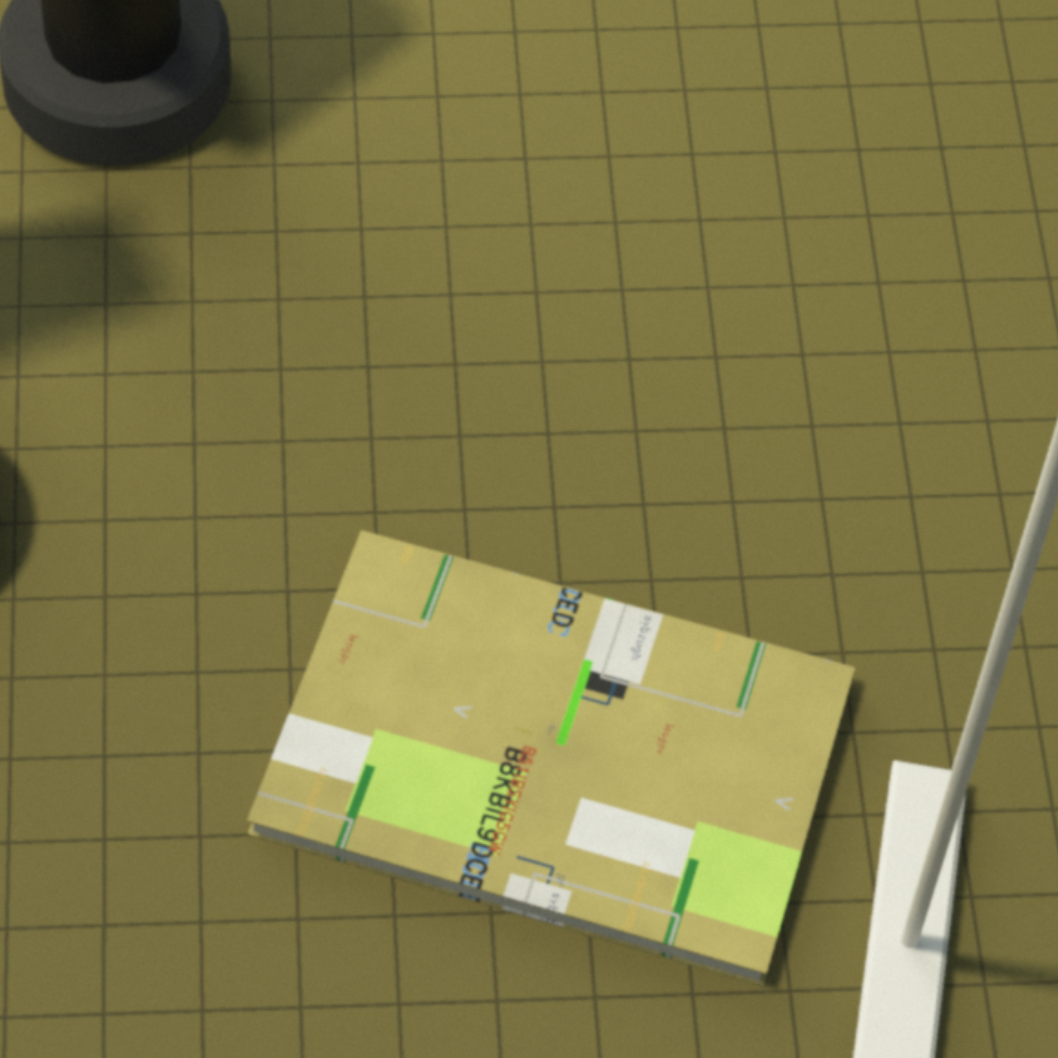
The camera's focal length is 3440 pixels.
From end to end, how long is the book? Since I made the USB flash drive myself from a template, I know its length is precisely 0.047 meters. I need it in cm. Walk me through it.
Distance ~ 138.8 cm
Endpoints: (301, 679), (808, 827)
Apparent size = sqrt((808 - 301)**2 + (827 - 679)**2) = 528 px
Physical size = distance * apparent size / focal length = 138.8 * 528 / 3440 = 21.3 cm
